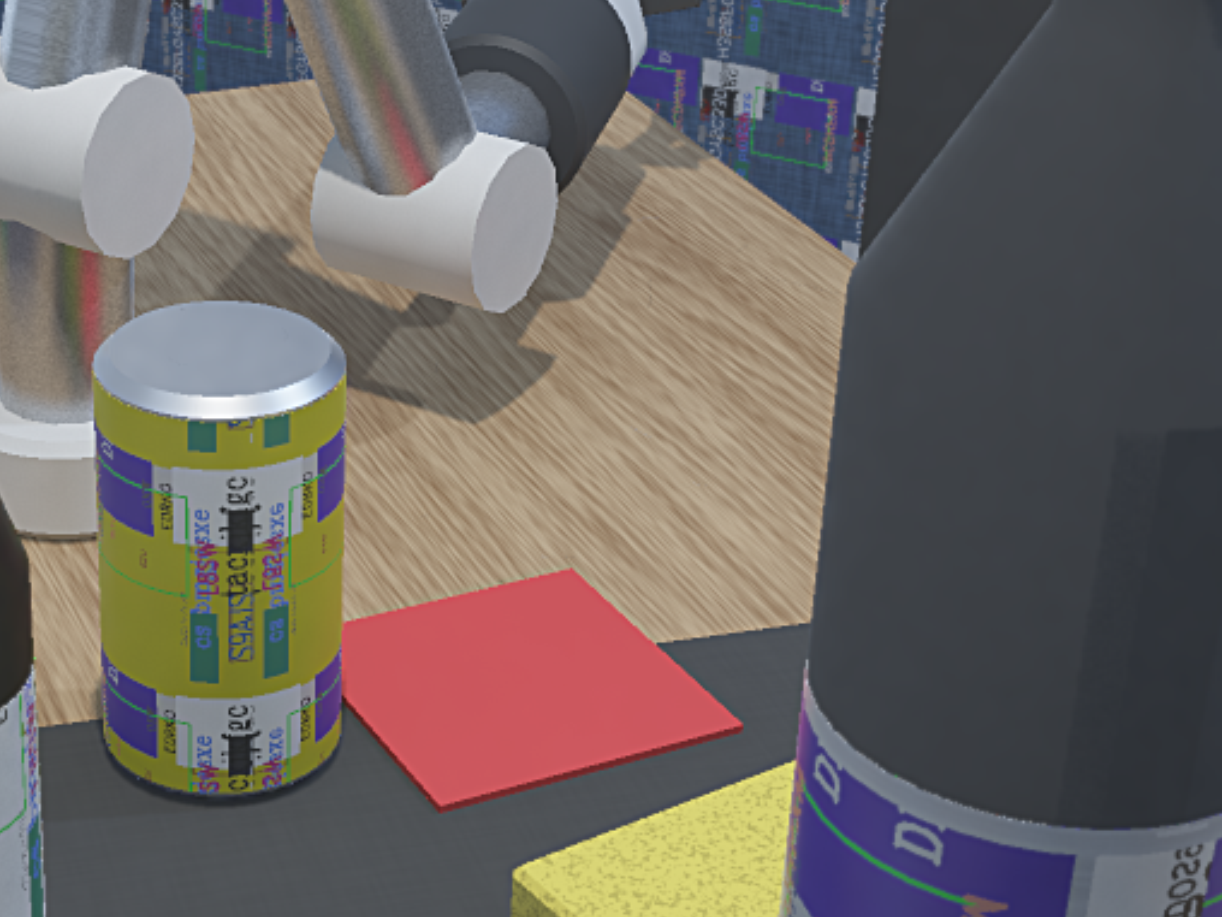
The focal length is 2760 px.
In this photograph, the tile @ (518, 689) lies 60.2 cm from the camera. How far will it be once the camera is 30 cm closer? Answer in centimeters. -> That would be 30.2 cm.
